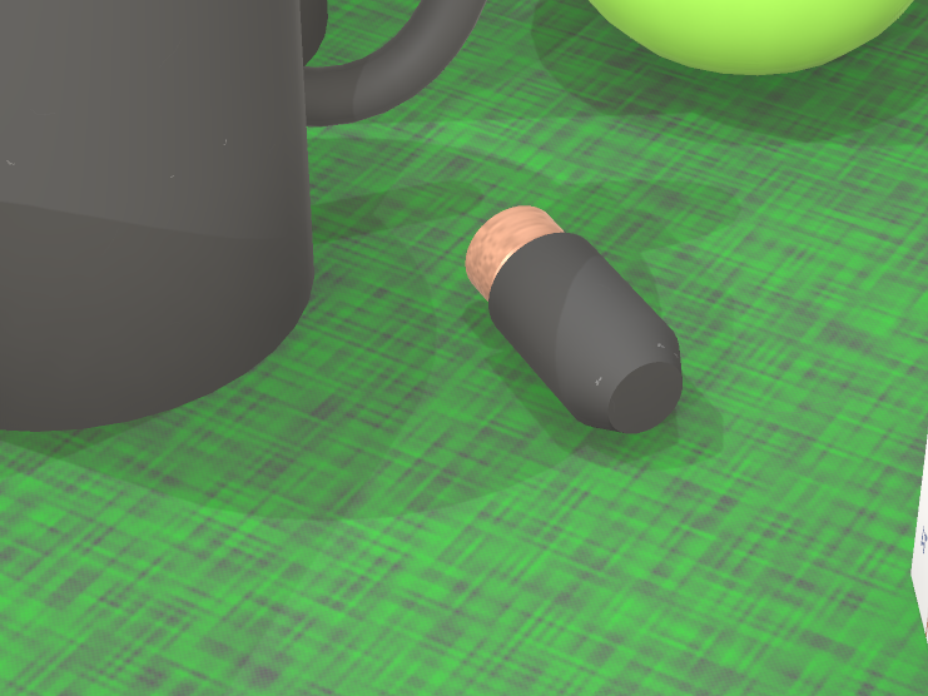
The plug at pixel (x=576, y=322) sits 42.3 centimetres from the camera.
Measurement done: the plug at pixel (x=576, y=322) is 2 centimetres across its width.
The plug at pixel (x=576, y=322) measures 2 centimetres across.
